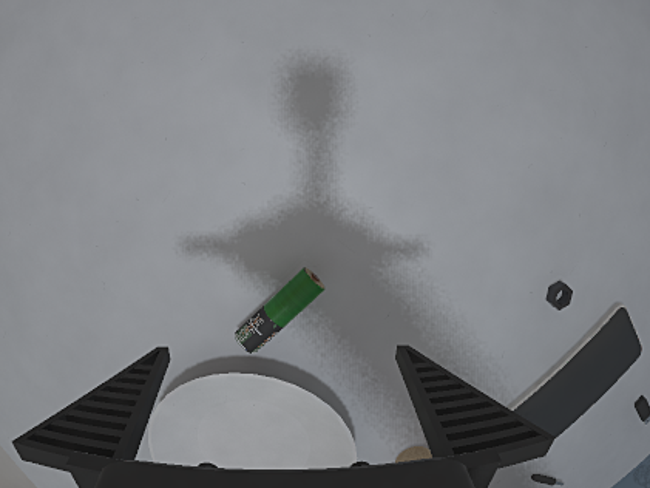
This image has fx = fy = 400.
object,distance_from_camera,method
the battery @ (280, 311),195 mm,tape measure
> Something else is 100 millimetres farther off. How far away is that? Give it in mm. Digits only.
295
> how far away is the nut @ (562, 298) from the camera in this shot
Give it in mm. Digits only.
212
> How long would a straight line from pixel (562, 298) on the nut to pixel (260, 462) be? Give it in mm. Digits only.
210
